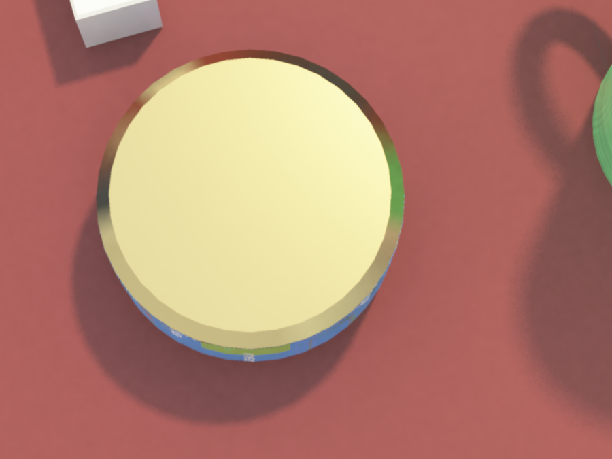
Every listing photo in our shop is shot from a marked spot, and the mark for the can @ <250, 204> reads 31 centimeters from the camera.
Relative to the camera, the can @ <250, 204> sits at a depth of 31 centimeters.
